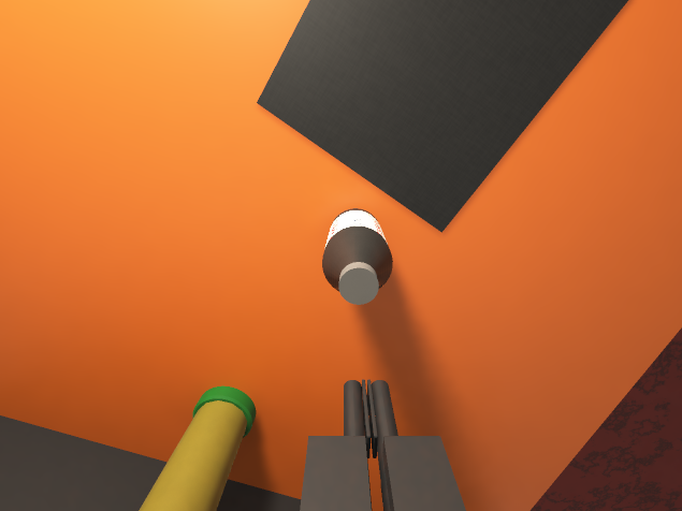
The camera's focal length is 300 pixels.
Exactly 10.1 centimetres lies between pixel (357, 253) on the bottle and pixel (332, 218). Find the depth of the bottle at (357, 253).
17.9 centimetres
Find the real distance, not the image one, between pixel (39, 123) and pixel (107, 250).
11.5 centimetres
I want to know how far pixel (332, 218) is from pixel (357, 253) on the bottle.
10.1 centimetres
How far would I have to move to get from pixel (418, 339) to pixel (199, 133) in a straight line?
27.7 centimetres
